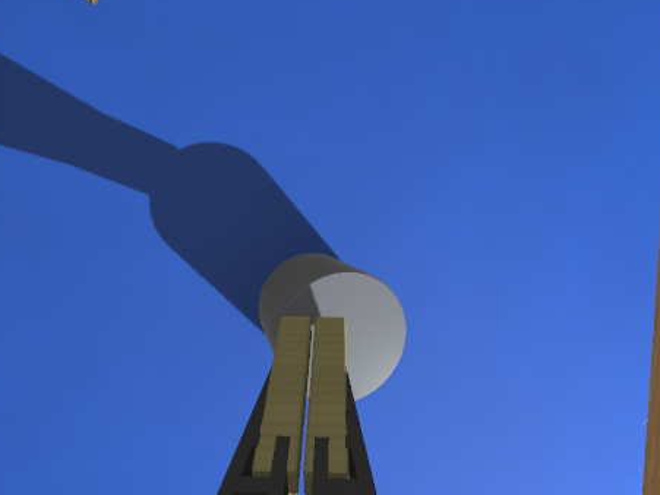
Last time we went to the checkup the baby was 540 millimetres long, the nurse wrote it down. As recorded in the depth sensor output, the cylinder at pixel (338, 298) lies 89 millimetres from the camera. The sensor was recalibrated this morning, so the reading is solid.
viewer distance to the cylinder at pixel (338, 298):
89 millimetres.
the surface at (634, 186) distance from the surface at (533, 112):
56 millimetres.
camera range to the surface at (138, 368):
109 millimetres.
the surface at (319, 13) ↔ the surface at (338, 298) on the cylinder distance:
81 millimetres.
